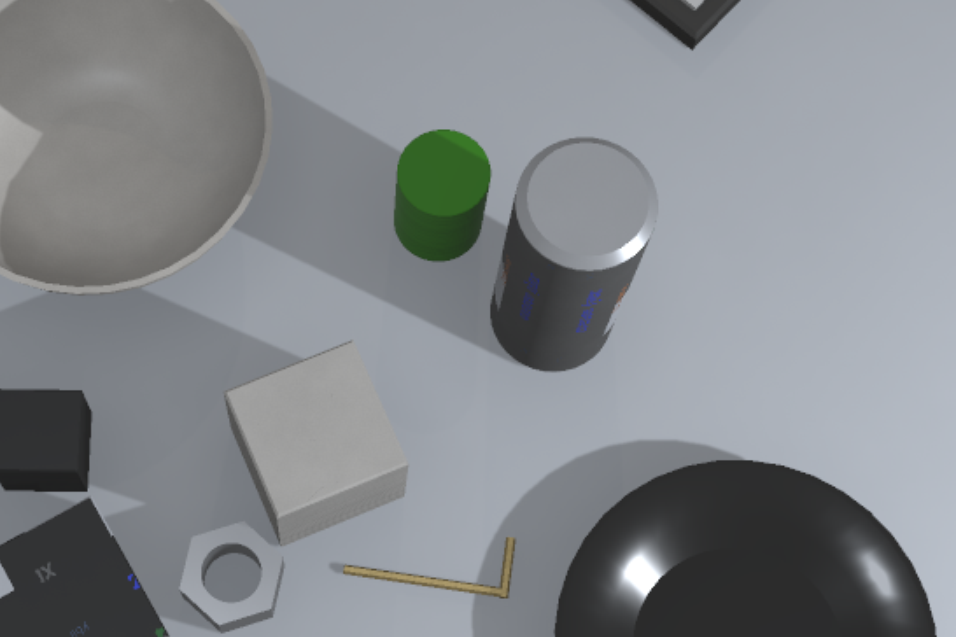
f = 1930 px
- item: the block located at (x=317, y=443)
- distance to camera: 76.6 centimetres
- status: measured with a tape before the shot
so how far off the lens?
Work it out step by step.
Depth ≈ 76.6 cm (given)
No estimate is needed, so the answer is 76.6 cm.
